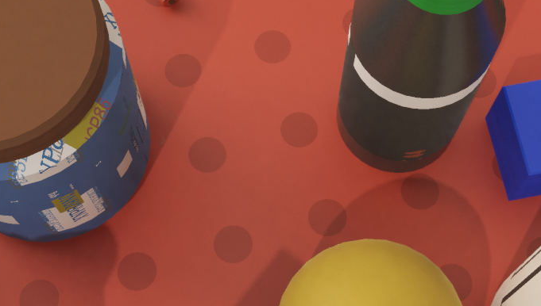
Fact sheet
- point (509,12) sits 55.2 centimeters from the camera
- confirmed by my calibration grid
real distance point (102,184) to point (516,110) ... 20.1 centimeters
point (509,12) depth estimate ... 55.2 centimeters
